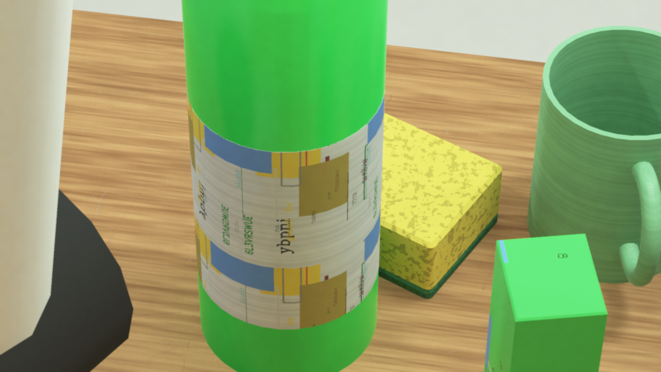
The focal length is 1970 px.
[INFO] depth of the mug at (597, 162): 95 cm.
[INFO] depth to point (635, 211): 97 cm.
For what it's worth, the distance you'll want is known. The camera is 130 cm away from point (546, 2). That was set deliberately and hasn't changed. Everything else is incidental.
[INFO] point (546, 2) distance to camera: 130 cm.
